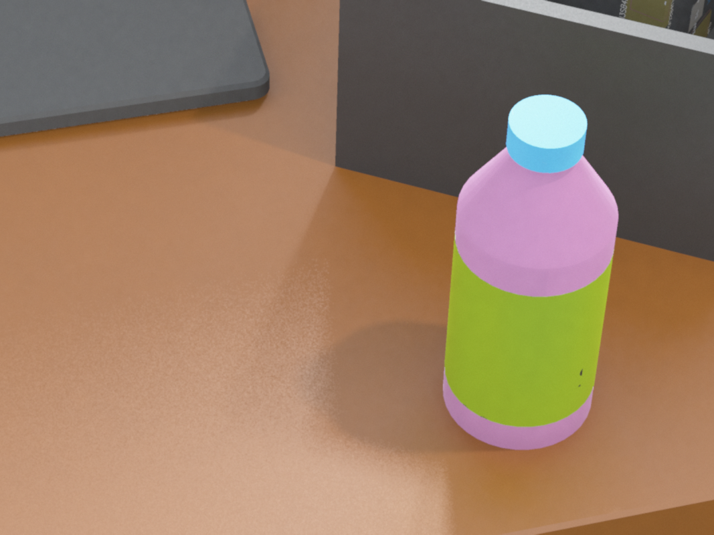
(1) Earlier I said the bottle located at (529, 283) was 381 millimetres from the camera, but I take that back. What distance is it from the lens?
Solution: 958 millimetres
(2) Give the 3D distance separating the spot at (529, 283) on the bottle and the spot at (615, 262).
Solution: 159 millimetres
